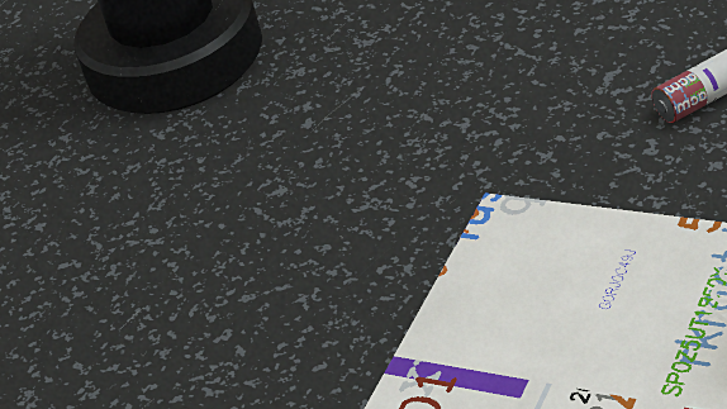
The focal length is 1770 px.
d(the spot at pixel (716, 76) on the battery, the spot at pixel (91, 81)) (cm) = 37.1
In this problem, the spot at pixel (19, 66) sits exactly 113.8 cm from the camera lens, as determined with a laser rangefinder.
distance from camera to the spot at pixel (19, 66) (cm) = 113.8
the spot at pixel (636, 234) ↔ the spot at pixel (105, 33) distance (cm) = 36.7
